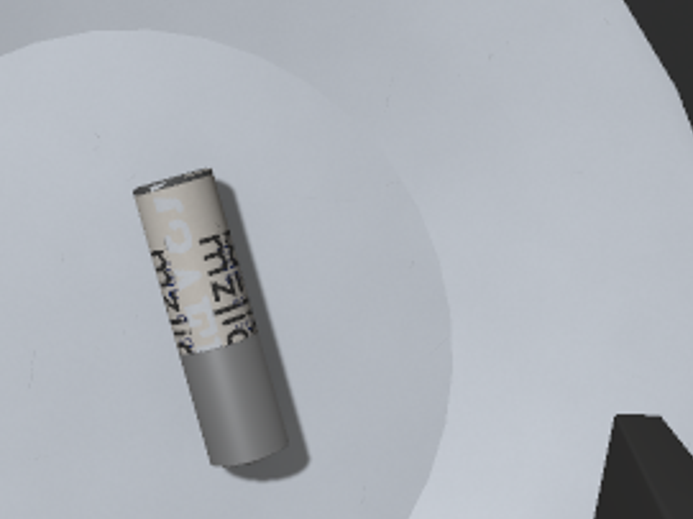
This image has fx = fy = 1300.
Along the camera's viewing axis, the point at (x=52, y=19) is 22.2 cm out.
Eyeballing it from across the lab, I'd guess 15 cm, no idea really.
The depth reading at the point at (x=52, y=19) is 22.2 cm.
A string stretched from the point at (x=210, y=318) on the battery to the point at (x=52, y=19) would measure 5.9 cm.
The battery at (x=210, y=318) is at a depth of 21.8 cm.
